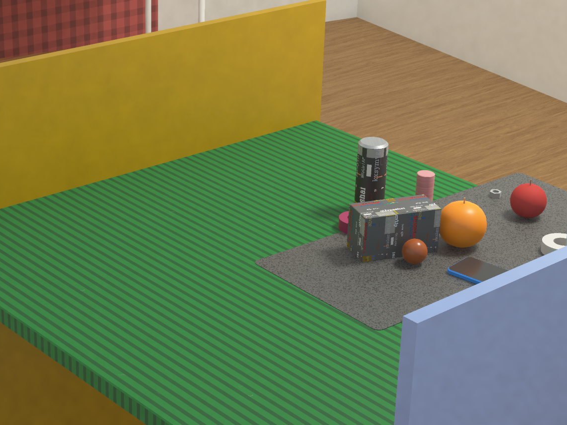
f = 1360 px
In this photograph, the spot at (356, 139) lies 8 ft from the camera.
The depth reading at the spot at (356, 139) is 8 ft.
